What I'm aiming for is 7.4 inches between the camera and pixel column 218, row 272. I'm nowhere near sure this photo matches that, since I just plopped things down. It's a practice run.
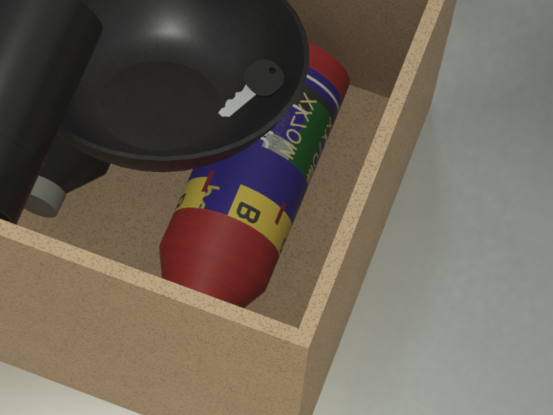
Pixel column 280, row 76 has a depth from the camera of 37.9 inches.
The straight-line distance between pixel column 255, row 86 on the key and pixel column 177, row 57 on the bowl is 2.7 inches.
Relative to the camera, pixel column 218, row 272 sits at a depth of 38.6 inches.
